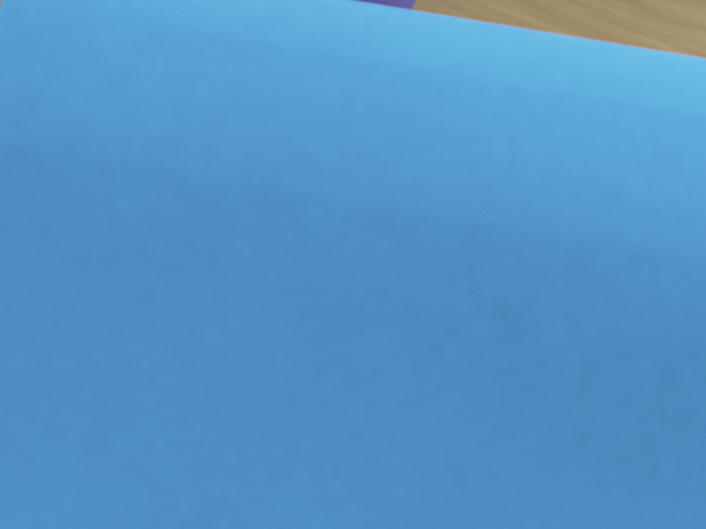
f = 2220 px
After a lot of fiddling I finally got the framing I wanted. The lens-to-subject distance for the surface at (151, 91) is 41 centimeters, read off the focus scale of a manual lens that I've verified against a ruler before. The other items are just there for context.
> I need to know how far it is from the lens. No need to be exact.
41 centimeters
